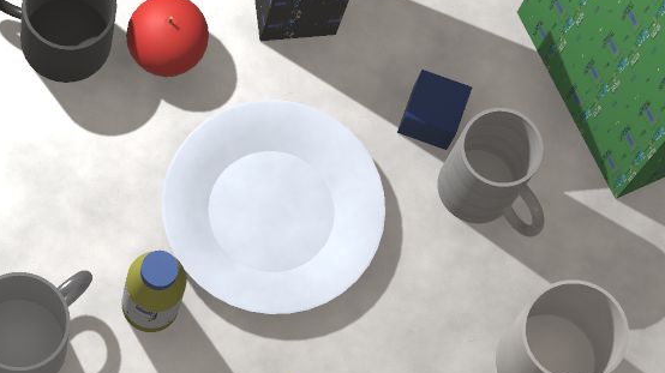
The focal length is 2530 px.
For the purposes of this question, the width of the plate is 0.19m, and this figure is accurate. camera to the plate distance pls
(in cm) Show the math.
Physical size = 19.0 cm (as stated)
Endpoints: (162, 206), (384, 206)
Size in pixels = 384 - 162 = 222 px
Depth = focal length × physical size / size in pixels = 2530 × 19.0 / 222 = 216.5 cm
